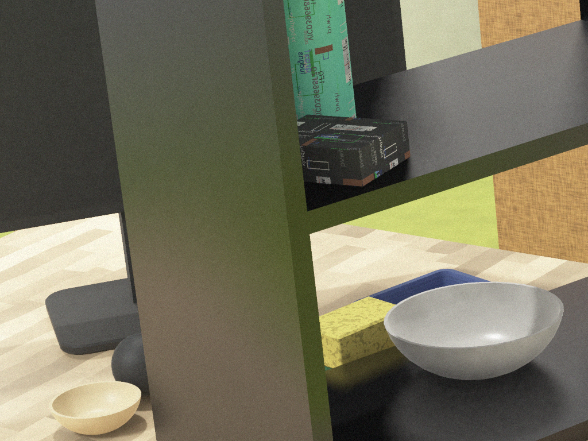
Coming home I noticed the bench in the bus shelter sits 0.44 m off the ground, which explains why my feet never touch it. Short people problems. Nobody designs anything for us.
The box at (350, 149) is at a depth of 1.74 m.
